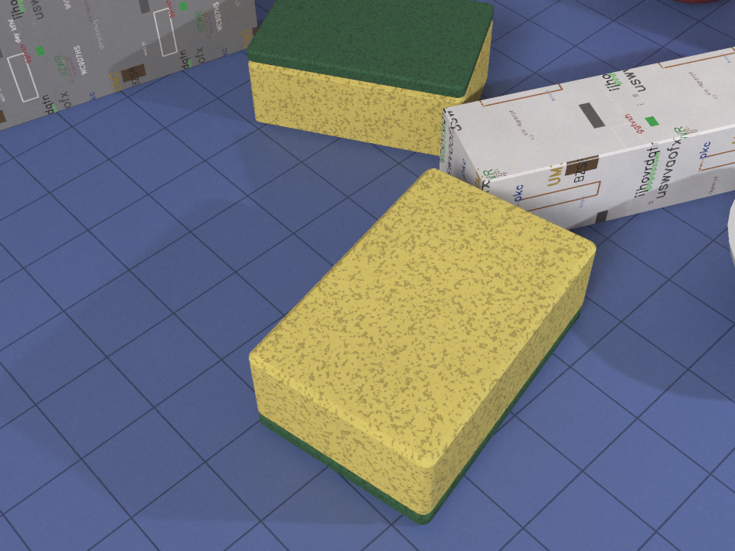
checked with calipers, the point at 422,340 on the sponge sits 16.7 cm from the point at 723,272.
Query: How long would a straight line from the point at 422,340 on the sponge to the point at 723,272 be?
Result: 16.7 cm
